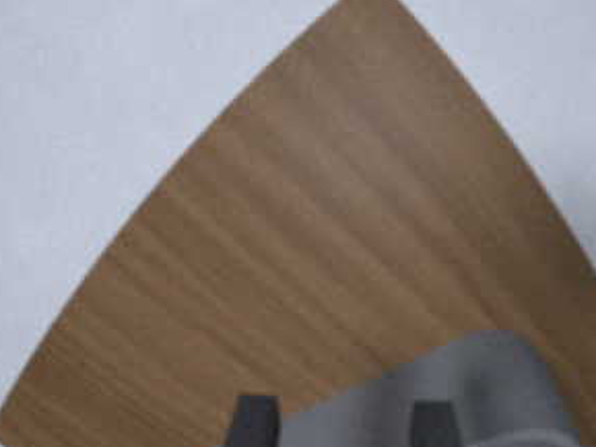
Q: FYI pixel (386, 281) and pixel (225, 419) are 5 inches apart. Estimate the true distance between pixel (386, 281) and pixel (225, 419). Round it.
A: 5 inches
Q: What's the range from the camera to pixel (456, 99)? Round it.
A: about 6 inches
